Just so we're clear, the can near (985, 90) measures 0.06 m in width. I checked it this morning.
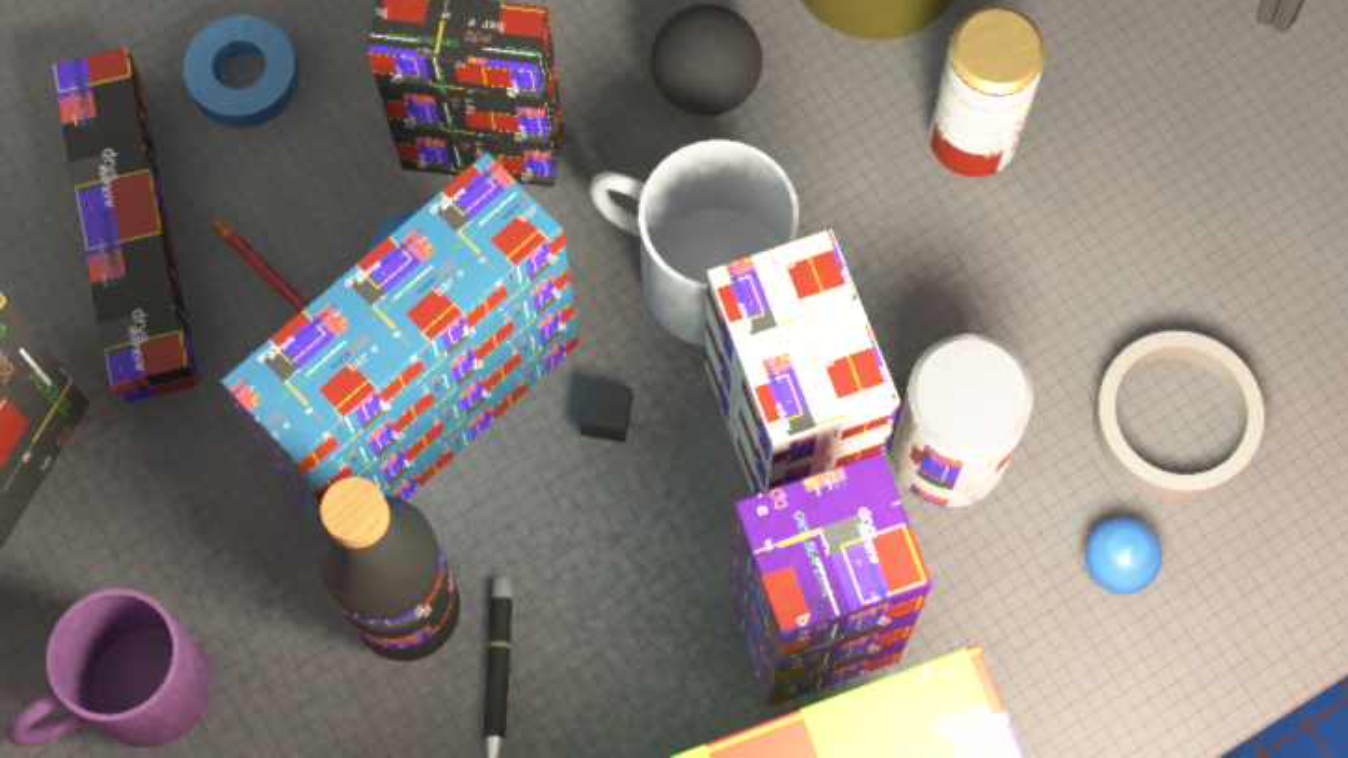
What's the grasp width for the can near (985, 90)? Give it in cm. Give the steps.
Real size = 6.0 cm (as stated)
So the width is 6.0 cm.
